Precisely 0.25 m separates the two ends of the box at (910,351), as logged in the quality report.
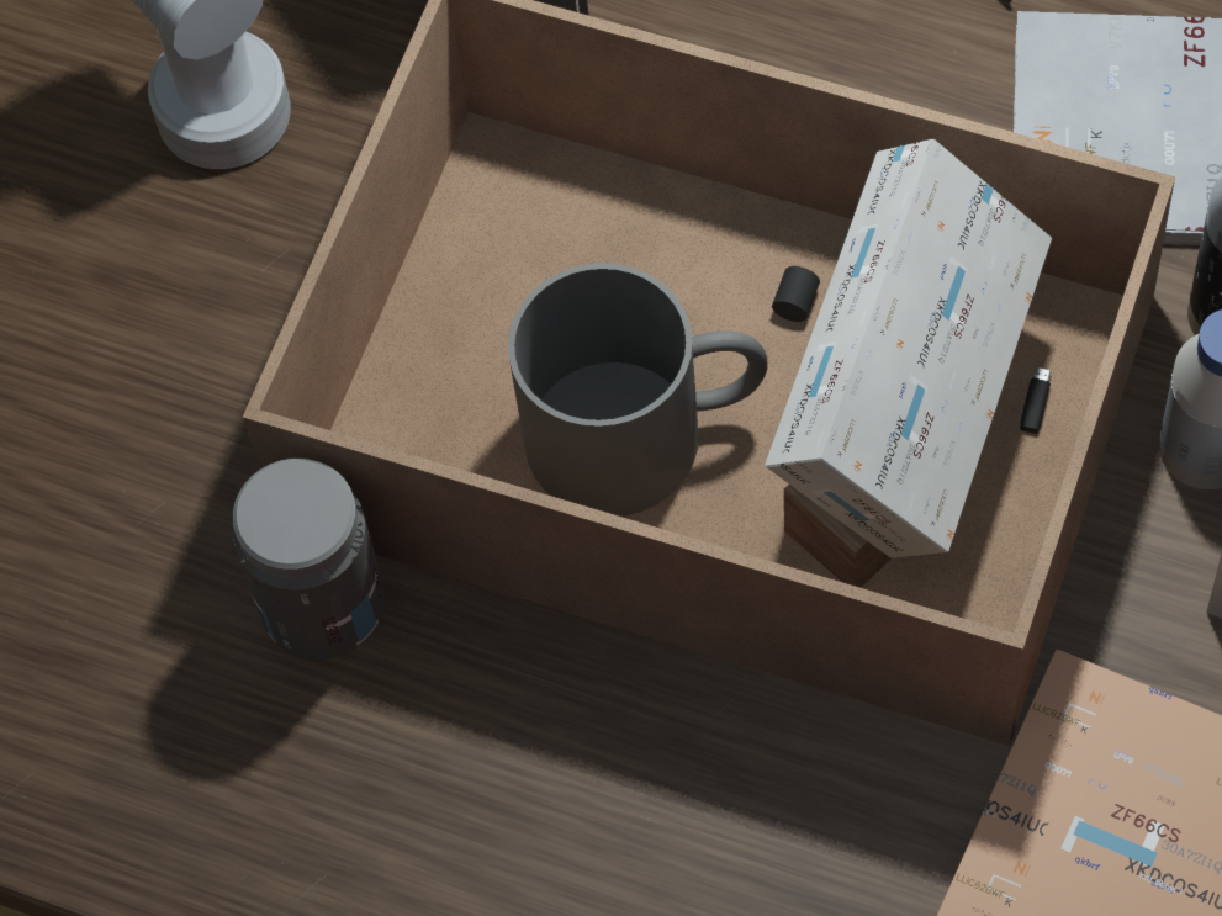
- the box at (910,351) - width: 0.13 m
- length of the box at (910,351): 0.25 m
